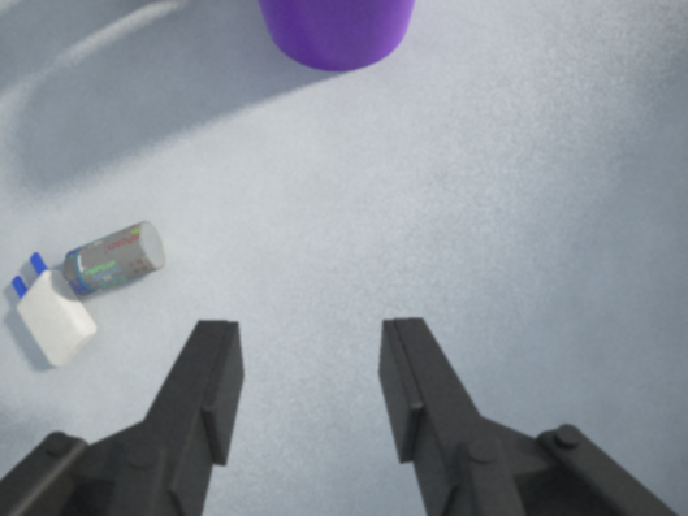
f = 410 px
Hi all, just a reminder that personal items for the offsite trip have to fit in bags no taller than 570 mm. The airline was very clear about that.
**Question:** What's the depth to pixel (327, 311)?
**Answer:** ~204 mm

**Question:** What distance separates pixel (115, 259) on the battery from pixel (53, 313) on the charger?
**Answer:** ~58 mm

